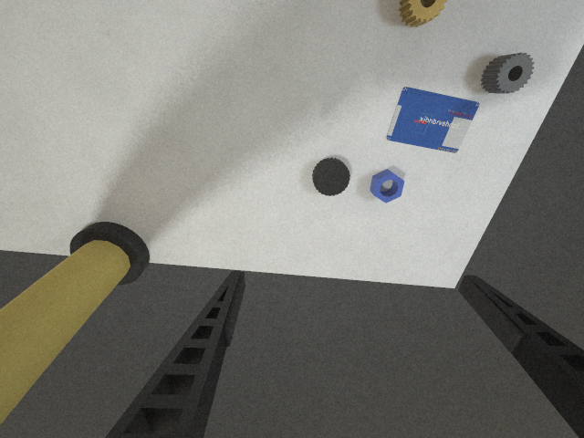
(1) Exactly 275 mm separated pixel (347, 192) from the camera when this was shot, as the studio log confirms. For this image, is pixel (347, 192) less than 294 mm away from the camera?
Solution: Yes.
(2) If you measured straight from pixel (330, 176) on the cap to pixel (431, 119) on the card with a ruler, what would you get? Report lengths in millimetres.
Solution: 108 mm.
